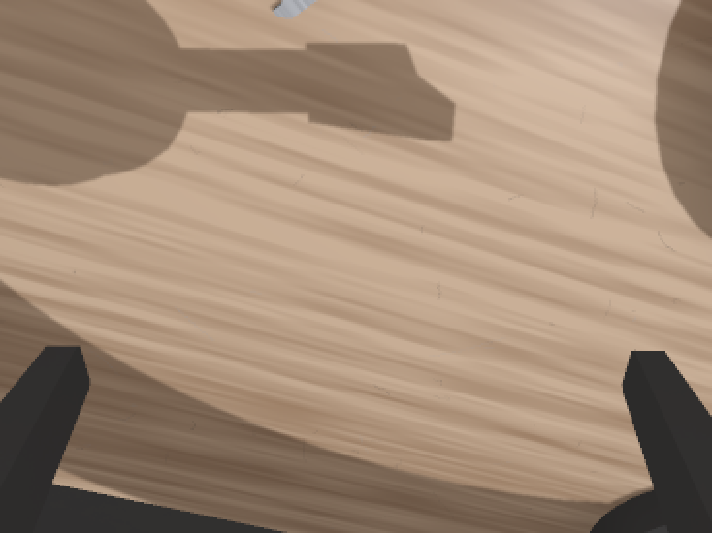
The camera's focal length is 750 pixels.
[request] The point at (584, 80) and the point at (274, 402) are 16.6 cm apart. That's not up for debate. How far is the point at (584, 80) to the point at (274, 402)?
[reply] 16.6 cm
